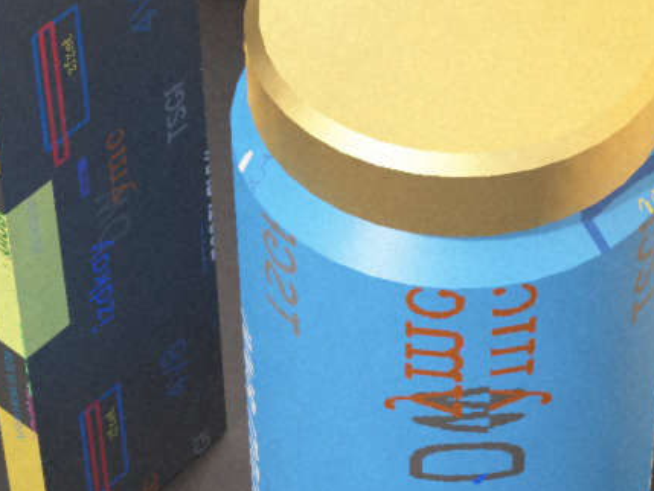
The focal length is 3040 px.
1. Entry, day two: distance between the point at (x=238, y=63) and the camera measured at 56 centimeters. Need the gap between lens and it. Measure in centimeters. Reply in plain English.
It's 56 cm.
